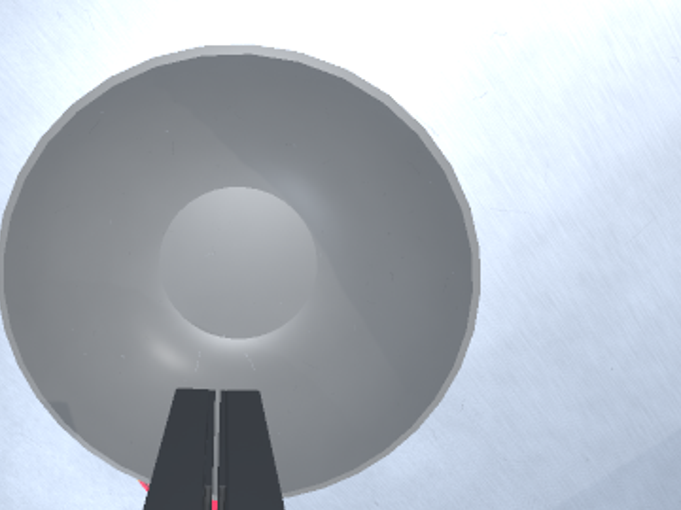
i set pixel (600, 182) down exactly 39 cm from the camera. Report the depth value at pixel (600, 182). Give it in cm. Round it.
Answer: 39 cm.
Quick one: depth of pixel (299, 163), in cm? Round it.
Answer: 34 cm.
